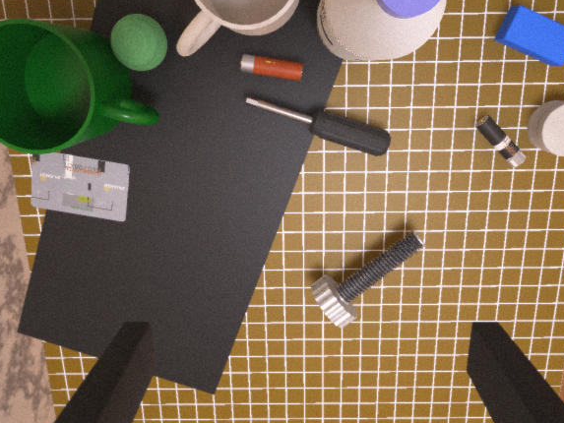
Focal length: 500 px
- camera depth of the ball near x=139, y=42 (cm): 37.4
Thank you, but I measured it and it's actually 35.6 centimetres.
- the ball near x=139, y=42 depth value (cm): 35.6
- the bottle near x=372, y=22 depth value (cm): 23.3
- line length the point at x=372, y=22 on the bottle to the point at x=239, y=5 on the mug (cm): 17.9
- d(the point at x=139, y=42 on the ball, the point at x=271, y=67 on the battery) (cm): 9.8
